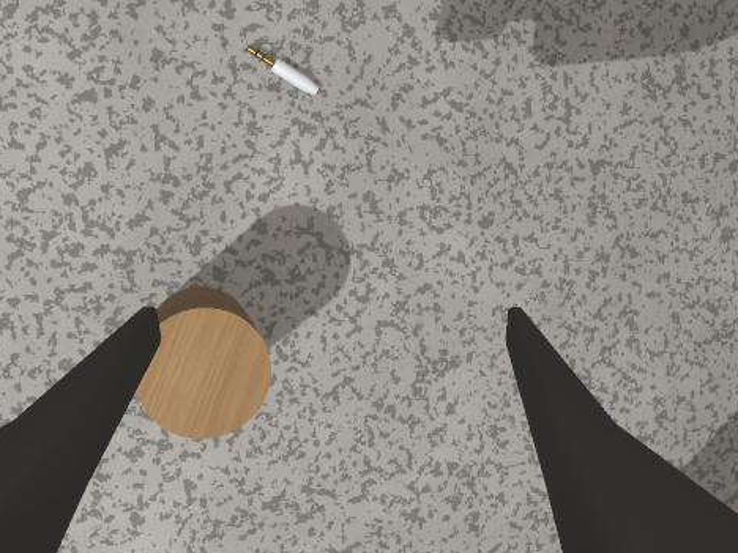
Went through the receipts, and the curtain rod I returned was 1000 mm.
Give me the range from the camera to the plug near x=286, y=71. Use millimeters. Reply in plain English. The plug near x=286, y=71 has a depth from the camera of 323 mm.
